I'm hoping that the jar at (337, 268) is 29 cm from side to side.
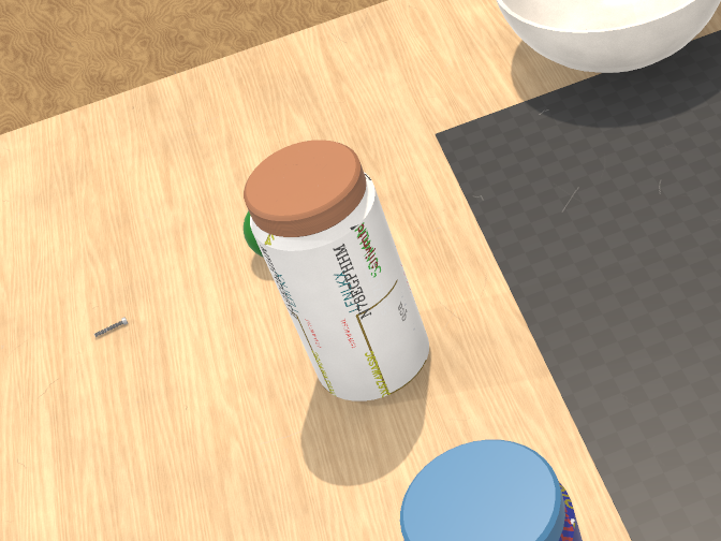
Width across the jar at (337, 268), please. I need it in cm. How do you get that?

Distance ≈ 70.8 cm
Edge pixels: (281, 296), (394, 245)
Apparent span = √((394 − 281)² + (296 − 245)²) = 124 px
Focal length ≈ 1350 px
Actual span = distance × apparent span ÷ focal length = 70.8 × 124 ÷ 1350 = 6.5 cm
